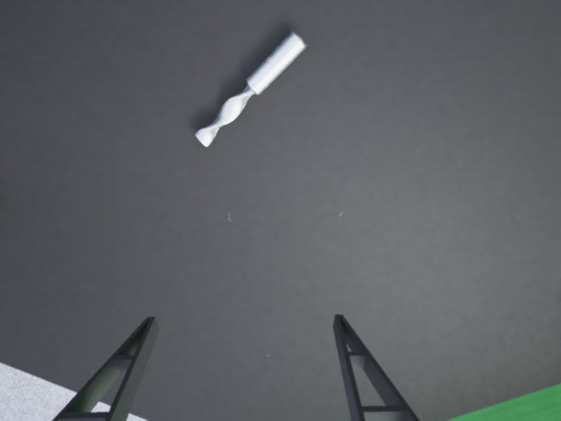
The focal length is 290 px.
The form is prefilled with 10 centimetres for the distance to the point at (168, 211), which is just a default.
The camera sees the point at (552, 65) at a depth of 17 centimetres.
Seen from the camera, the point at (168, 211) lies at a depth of 21 centimetres.
